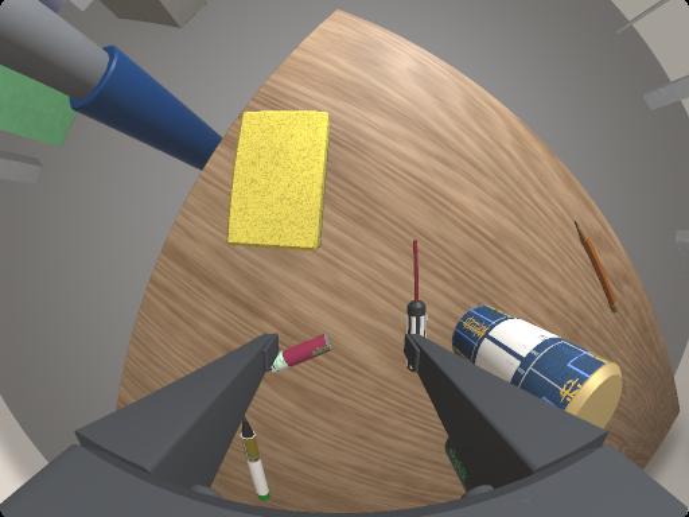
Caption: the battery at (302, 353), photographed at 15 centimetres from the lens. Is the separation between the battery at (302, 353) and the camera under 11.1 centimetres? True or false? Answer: false
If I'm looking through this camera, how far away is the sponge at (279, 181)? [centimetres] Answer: approximately 12.5 centimetres
